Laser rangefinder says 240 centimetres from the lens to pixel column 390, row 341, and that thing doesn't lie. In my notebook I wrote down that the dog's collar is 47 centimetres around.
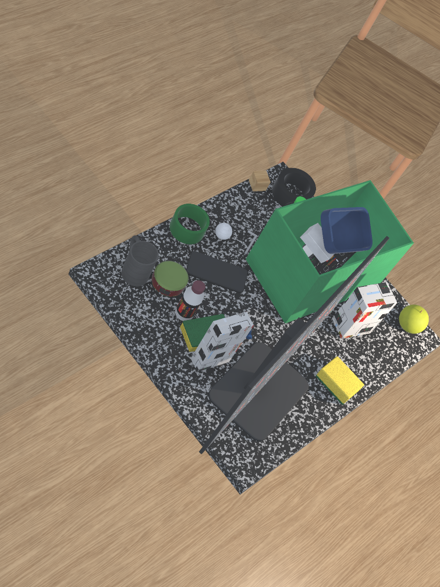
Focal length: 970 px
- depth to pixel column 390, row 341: 240 centimetres.
